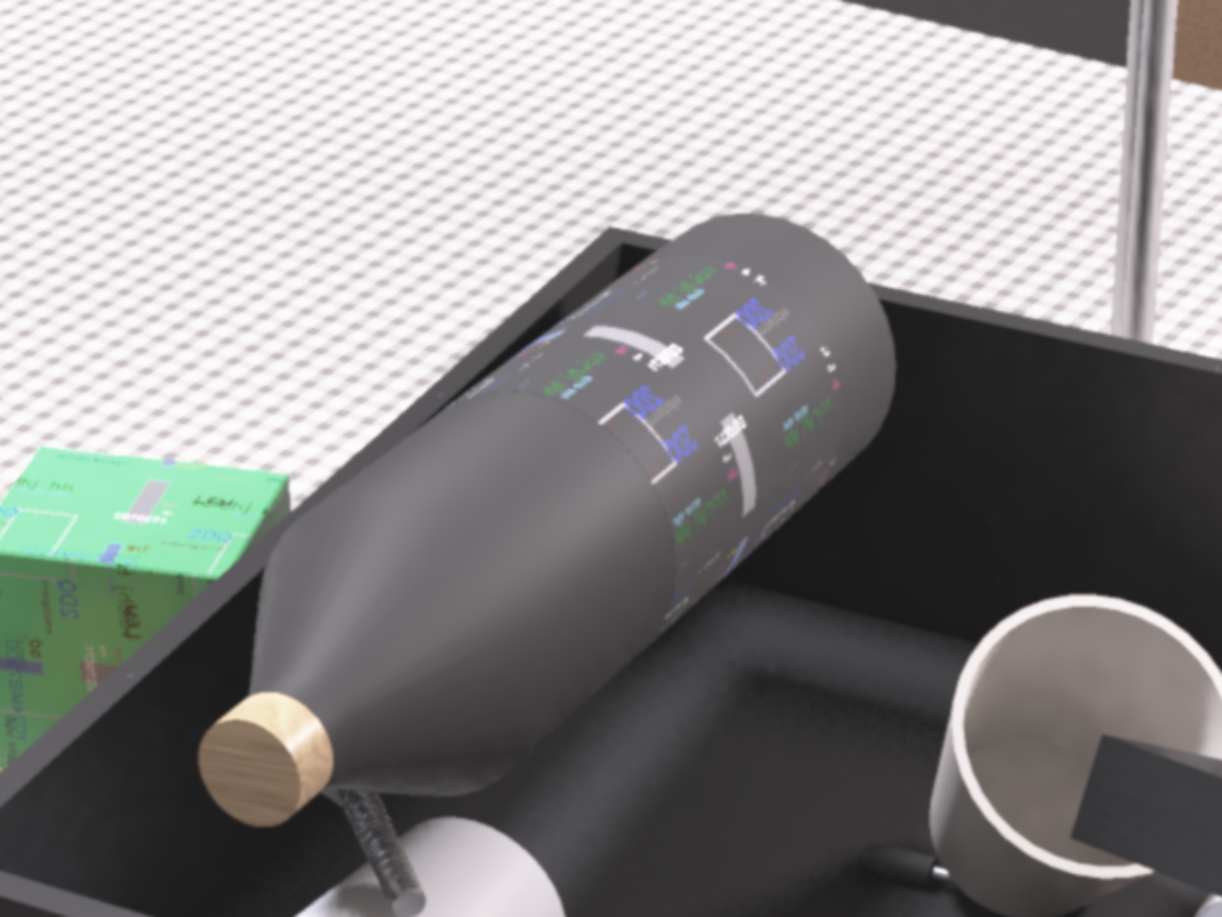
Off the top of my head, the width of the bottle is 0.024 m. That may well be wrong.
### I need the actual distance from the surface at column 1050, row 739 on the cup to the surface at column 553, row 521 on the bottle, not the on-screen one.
0.206 m

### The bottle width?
0.086 m

